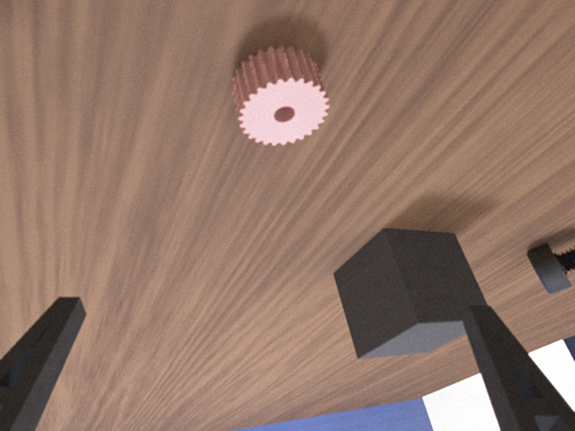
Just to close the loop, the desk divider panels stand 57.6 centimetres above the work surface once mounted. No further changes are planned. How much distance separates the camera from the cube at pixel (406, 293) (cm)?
20.8 centimetres
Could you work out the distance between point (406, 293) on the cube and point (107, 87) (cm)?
15.1 centimetres
